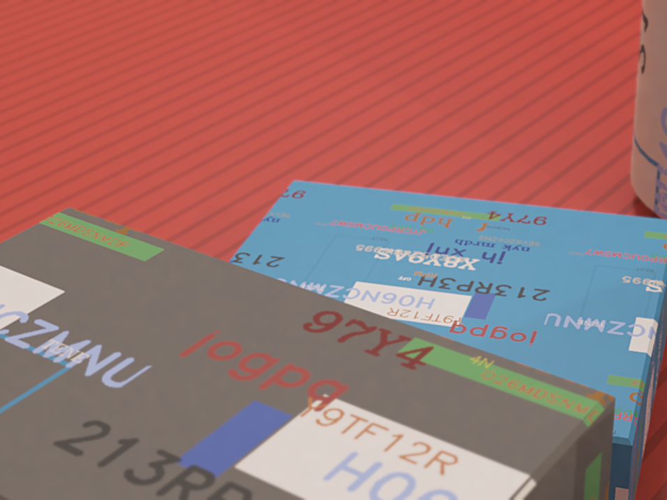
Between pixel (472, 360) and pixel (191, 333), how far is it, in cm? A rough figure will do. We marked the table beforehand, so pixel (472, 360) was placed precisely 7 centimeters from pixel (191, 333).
7 centimeters
